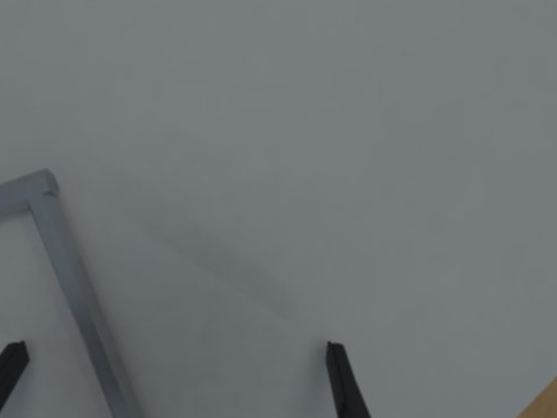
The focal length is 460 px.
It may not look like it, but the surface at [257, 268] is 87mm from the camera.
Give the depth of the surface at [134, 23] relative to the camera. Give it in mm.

81 mm from the camera.

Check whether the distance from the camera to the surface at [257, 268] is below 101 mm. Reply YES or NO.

YES.

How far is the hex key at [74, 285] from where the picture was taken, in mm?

The depth is 79 mm.

